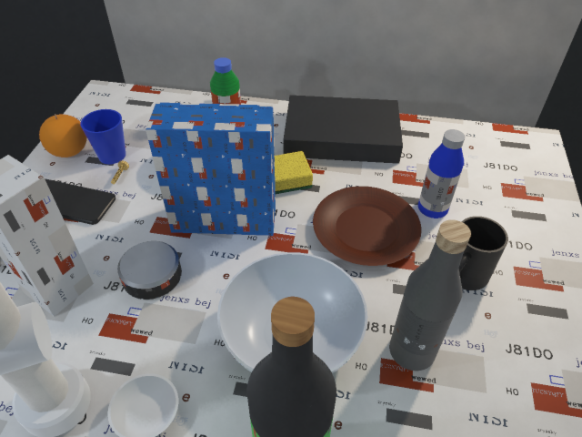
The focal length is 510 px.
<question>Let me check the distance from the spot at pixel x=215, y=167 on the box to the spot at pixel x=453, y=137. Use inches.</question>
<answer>13.5</answer>
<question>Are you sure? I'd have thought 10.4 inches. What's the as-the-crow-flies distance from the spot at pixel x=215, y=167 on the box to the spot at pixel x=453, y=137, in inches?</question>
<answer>13.5</answer>
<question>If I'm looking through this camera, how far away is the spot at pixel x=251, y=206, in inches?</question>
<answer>29.6</answer>
